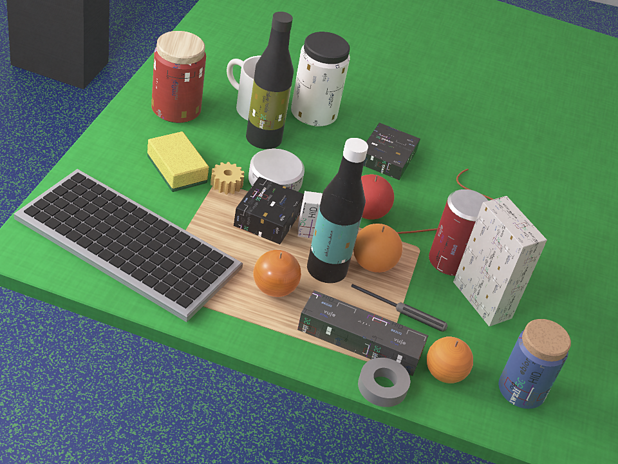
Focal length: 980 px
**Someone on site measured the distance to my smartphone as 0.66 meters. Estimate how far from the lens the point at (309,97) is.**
1.62 meters

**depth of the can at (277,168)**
1.51 meters

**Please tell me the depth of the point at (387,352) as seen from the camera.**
1.29 meters

